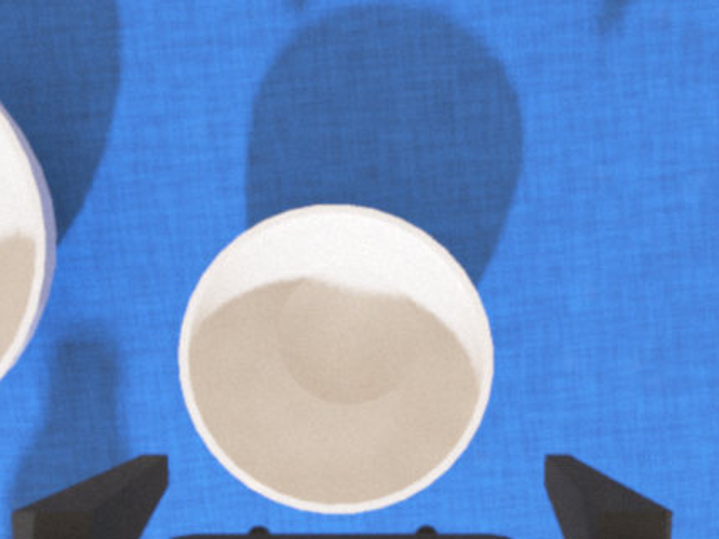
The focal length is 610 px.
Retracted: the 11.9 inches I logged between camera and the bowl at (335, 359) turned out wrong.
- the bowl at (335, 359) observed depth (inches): 10.2
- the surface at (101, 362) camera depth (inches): 10.7
